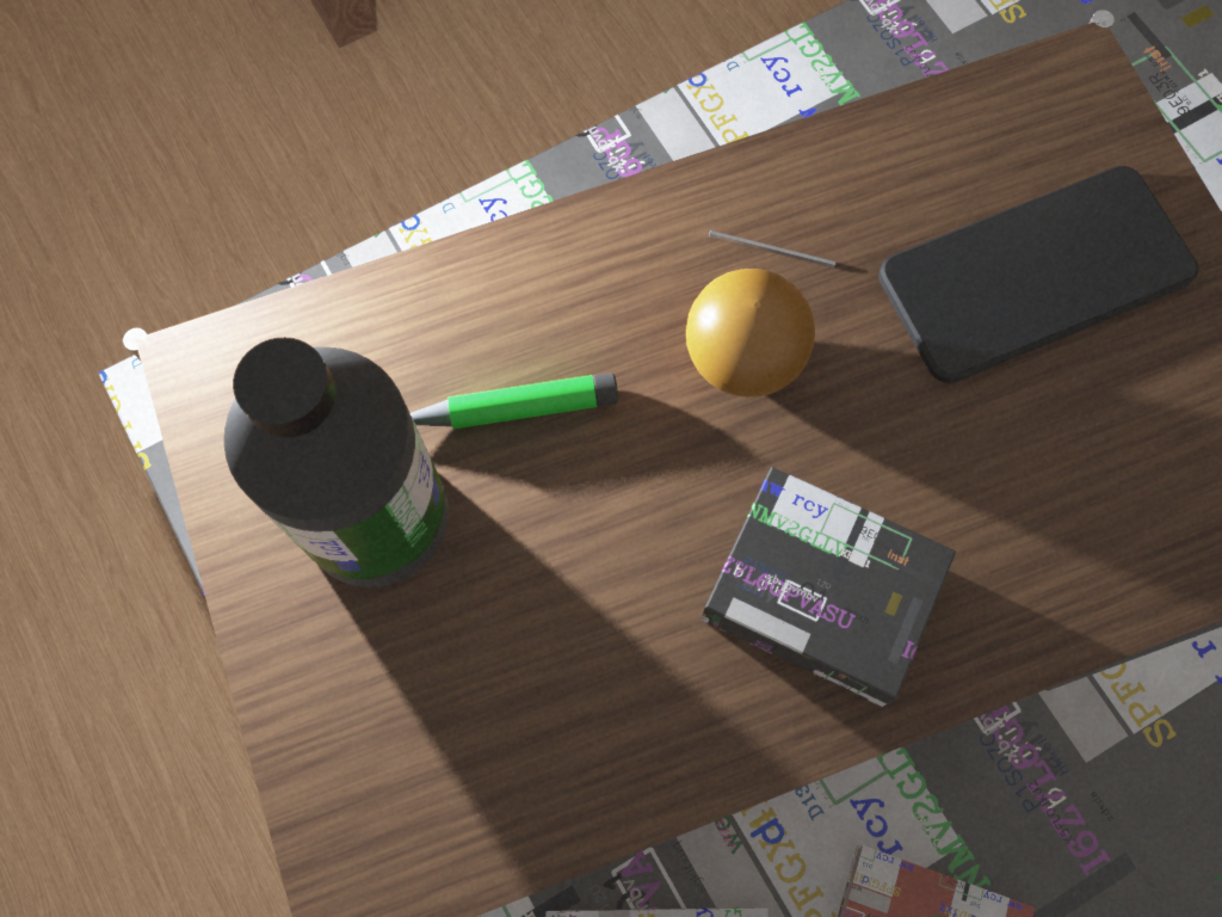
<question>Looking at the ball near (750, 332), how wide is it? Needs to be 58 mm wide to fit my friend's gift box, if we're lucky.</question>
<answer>55 mm</answer>
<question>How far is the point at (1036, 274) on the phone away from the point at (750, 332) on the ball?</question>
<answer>157 mm</answer>
